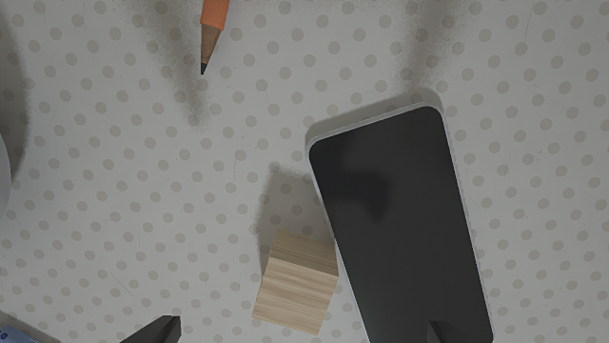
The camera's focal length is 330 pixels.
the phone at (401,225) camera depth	186 millimeters
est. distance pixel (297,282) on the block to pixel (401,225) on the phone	67 millimeters
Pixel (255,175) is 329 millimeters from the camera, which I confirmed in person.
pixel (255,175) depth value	329 millimeters
